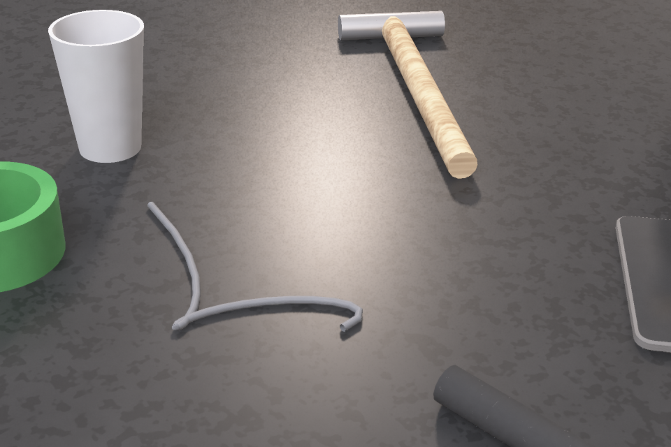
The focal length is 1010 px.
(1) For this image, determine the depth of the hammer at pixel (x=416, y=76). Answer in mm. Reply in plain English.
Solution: About 938 millimeters from the camera.
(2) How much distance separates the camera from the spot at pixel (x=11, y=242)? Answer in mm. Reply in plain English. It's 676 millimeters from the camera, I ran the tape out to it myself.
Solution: 676 millimeters, as you mentioned.
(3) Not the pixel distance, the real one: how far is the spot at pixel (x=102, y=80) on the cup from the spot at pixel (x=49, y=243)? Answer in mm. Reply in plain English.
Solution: Straight line: 155 millimeters.
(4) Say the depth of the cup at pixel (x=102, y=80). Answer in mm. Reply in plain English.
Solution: The depth is 792 millimeters.
